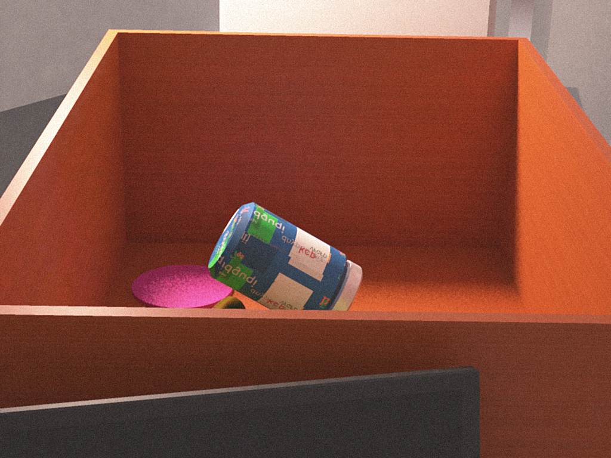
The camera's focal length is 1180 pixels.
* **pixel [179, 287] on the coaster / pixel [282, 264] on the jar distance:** 0.16m
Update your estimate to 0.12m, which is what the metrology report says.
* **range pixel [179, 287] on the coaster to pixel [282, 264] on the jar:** 0.12m
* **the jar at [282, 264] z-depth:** 0.73m
